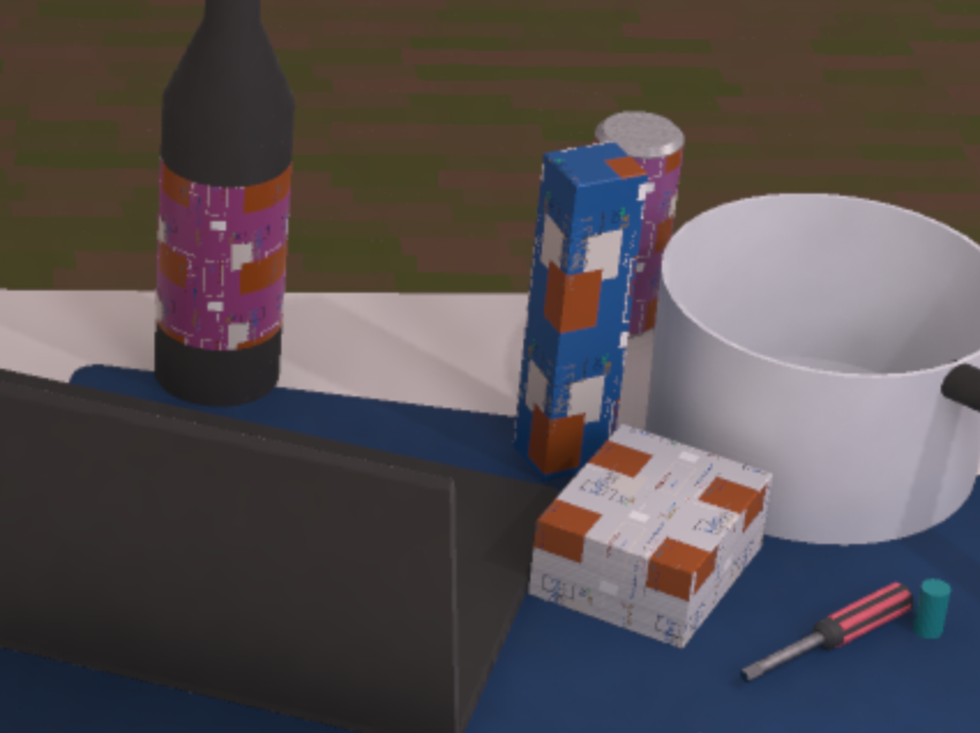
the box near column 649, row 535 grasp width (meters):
0.11
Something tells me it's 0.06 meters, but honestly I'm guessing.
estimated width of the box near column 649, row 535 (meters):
0.11
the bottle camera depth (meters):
1.93
